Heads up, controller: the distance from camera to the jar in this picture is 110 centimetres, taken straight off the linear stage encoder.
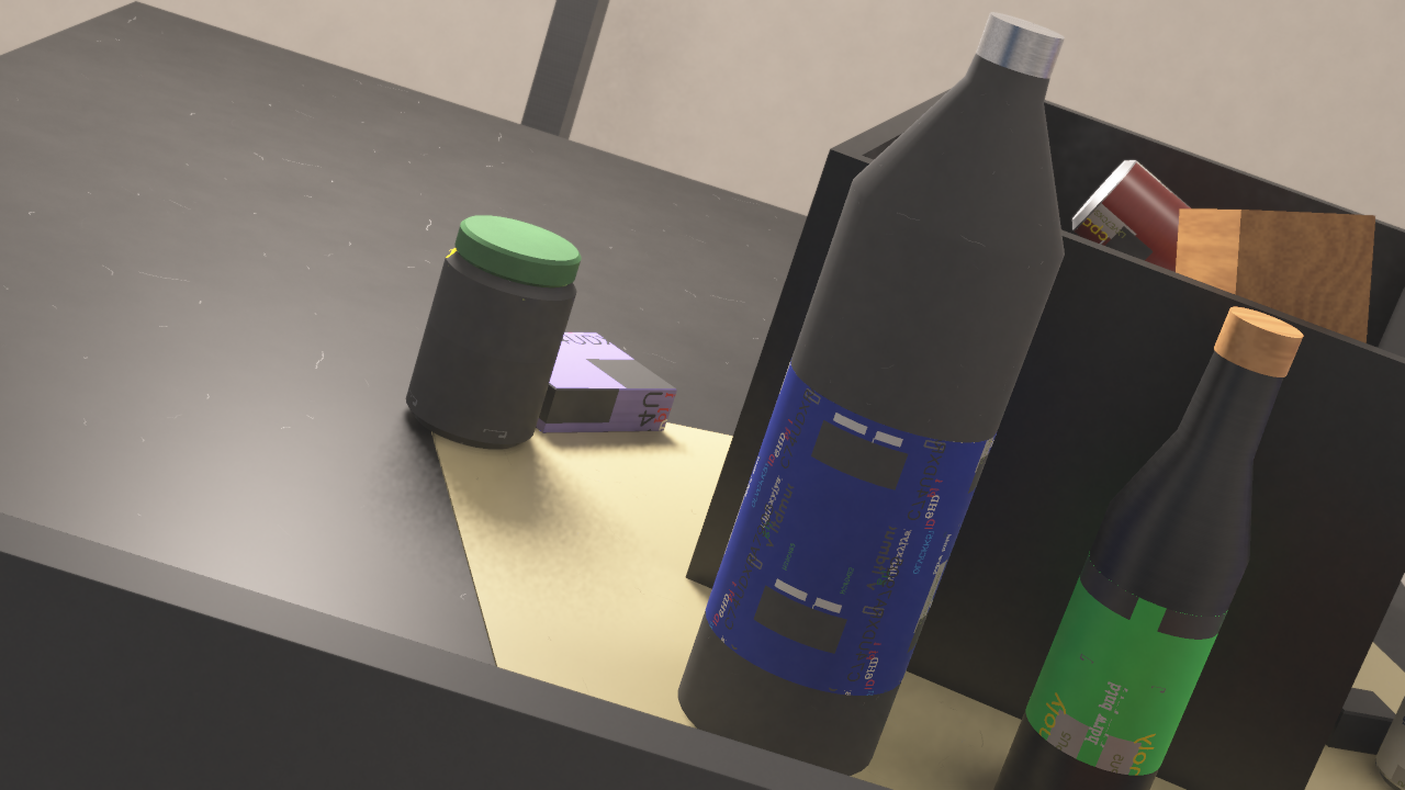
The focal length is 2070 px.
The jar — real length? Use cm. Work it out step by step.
Distance from the camera ≈ 110.0 cm (from the question)
Opposite edges: (462, 444), (525, 223)
Apparent size = √((525 - 462)² + (444 - 223)²) = 230 px
Physical size = distance from the camera × apparent size / focal length = 110.0 × 230 / 2070 = 12.2 cm
